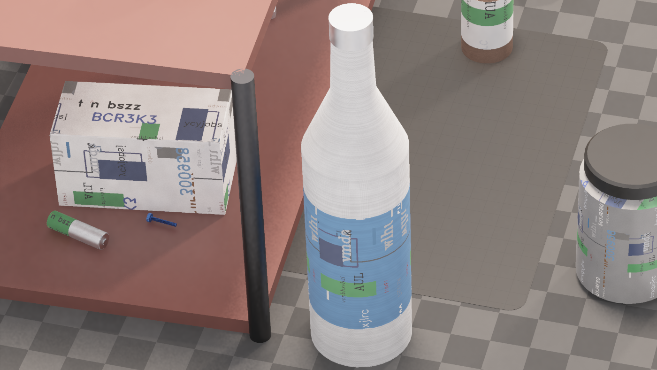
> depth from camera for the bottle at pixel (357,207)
1.91 meters
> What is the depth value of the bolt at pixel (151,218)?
2.12 meters
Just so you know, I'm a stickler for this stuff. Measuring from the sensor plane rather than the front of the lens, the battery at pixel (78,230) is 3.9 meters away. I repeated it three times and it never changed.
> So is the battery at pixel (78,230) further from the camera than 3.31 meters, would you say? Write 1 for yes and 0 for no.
1
